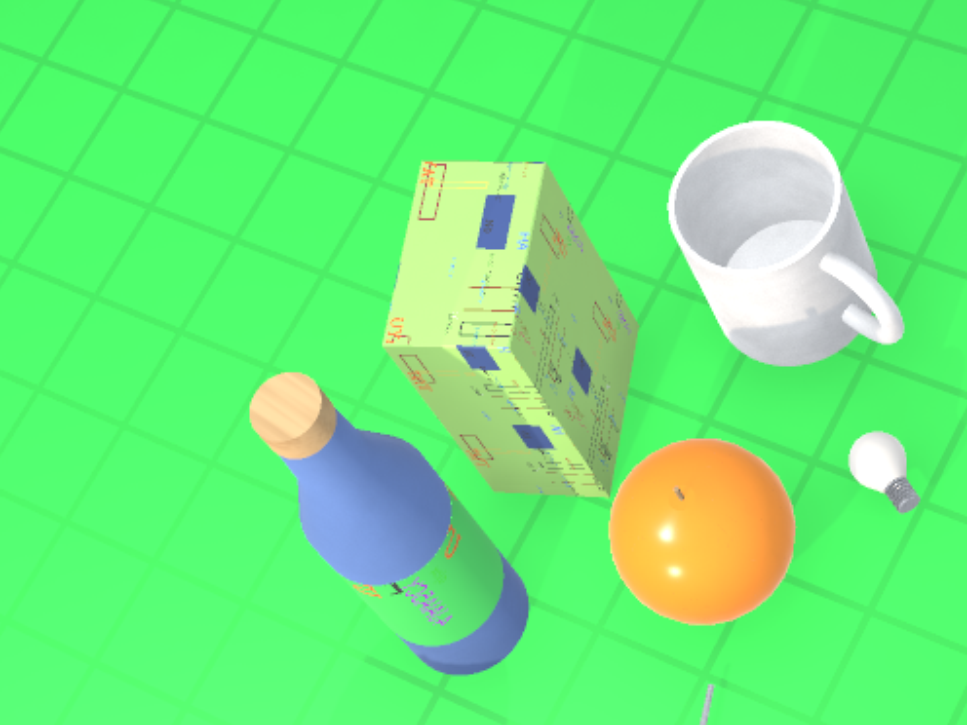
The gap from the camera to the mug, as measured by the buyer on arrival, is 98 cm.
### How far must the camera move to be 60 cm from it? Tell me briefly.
Going by the figure you gave, it's 38 cm.

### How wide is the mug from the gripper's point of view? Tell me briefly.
The physical width of the mug comes out to 5.7 cm.

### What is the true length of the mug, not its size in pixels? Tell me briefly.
Along its longest axis, the mug measures 9 cm.

